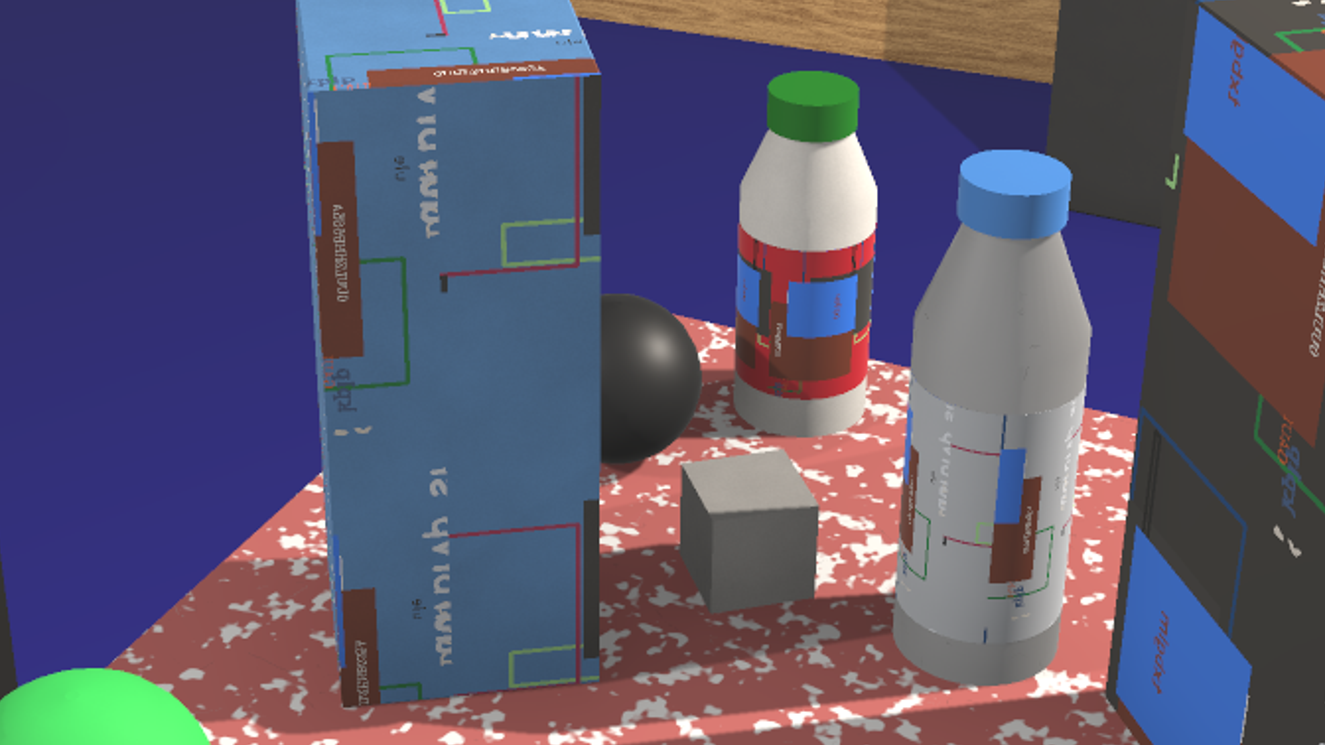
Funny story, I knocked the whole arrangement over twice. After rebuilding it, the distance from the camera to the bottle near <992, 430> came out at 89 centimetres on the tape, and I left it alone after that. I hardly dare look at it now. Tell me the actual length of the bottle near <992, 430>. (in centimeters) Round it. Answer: 22
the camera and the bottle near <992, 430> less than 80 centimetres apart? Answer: No
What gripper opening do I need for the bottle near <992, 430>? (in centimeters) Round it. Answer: 7
